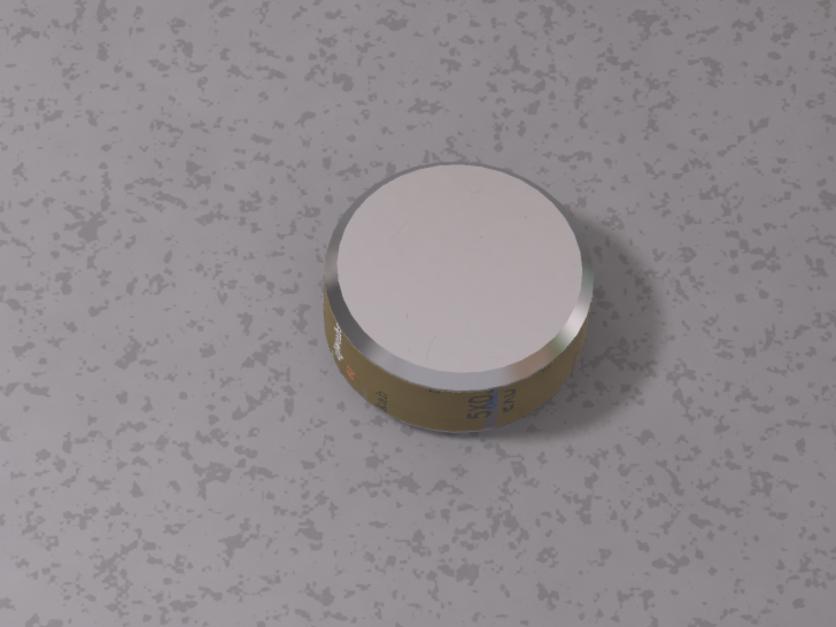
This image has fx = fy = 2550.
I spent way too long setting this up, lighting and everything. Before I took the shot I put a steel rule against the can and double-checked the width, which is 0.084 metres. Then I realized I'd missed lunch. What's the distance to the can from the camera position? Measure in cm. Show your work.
Real size = 8.4 cm, as given
Edge pixels: (324, 297), (591, 297)
Size in pixels = 591 - 324 = 267 px
Distance = focal length · real size / size in pixels = 2550 · 8.4 / 267 = 80.2 cm
